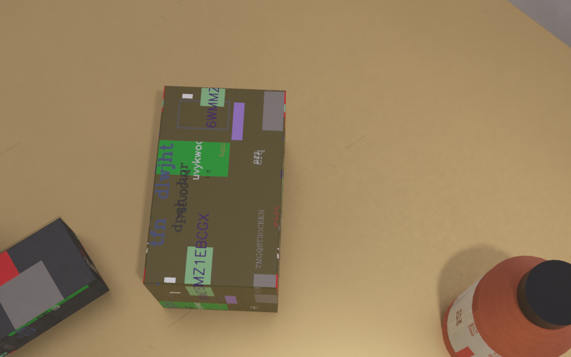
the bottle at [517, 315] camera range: 34.7 centimeters.
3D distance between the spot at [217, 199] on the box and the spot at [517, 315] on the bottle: 16.5 centimeters.
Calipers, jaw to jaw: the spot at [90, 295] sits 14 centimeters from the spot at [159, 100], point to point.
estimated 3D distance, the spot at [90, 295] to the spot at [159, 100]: 14 centimeters.
